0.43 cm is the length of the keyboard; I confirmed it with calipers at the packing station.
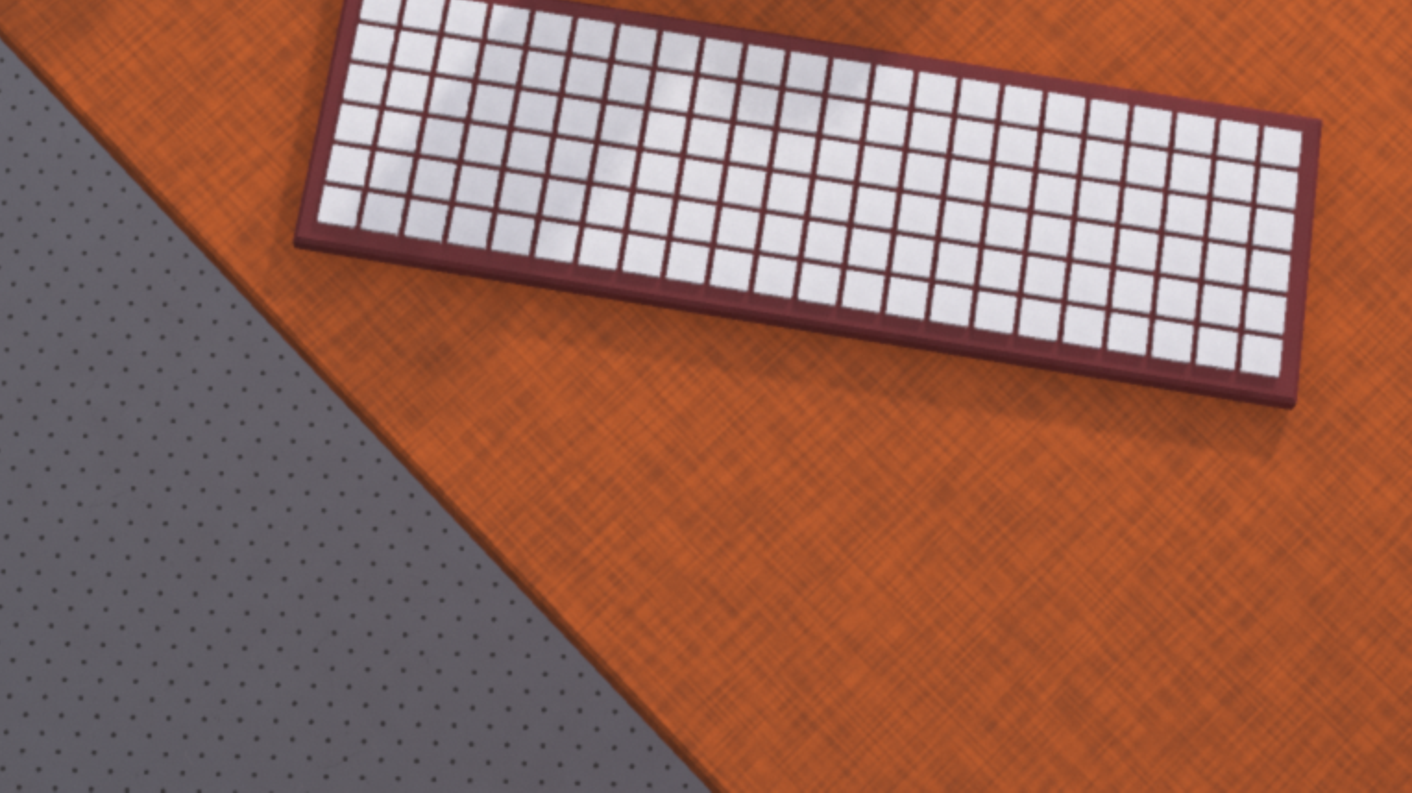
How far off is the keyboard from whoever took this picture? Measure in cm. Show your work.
0.43 cm can't be right, so I'll go by the picture.
Real size ≈ 43.2 cm
Opposite edges: (322, 105), (1307, 264)
Apparent size = √((1307 - 322)² + (264 - 105)²) = 998 px
Focal length ≈ 3050 px
Distance from the camera = focal length × real size / apparent size = 3050 × 43.2 / 998 = 132.0 cm
